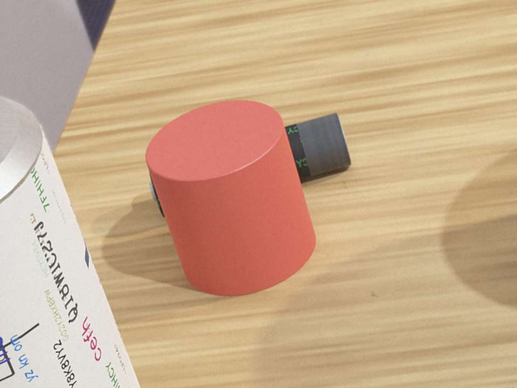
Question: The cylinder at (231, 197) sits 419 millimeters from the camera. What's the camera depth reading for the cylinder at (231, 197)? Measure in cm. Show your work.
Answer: Distance from the camera: about 41.9 cm (from the question)
There's nothing to calculate: the depth is 41.9 cm.
